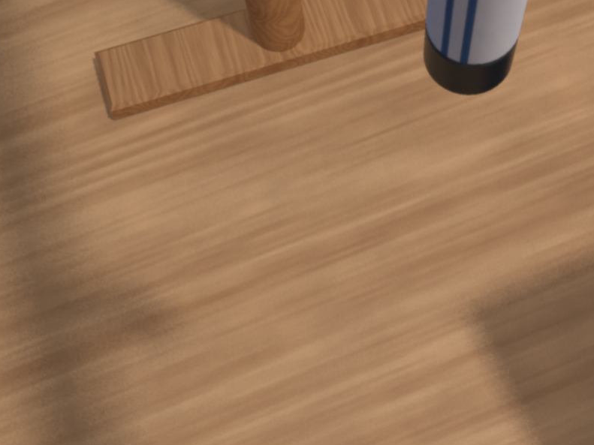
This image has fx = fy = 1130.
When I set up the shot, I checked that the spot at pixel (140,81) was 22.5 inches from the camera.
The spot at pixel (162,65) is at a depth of 22.6 inches.
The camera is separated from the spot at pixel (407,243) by 21.6 inches.
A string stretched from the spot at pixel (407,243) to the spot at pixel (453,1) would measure 16 inches.
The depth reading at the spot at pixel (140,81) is 22.5 inches.
